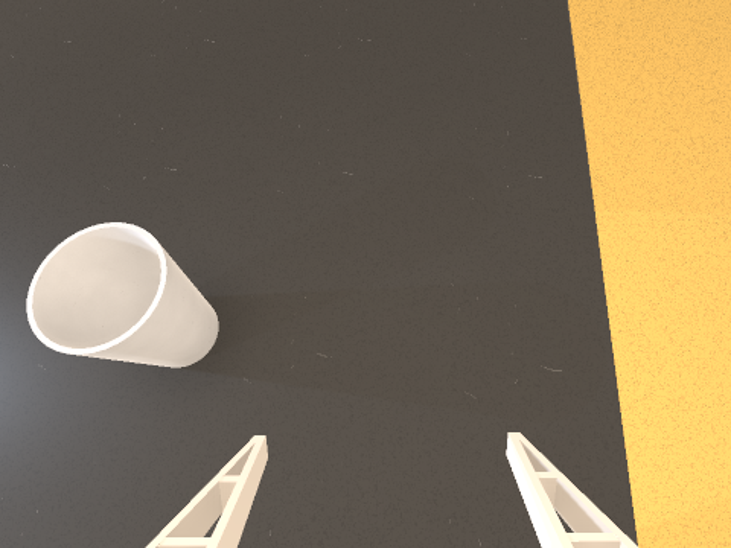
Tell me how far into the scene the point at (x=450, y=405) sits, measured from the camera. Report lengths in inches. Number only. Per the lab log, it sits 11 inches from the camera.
11
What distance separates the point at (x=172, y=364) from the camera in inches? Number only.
11.4
